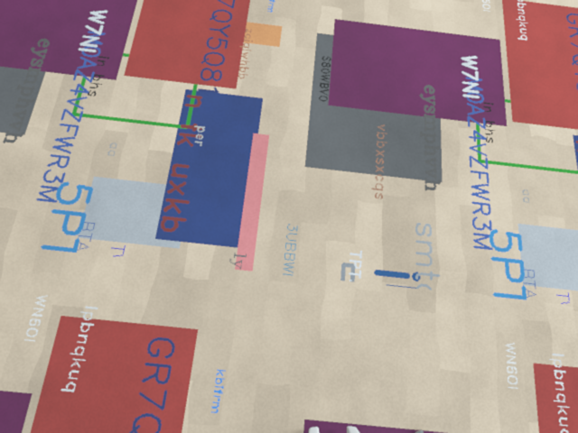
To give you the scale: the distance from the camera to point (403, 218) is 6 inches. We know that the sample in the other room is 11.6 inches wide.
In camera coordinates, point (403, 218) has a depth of 6 inches.
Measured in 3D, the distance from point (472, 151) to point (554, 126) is 1.5 inches.
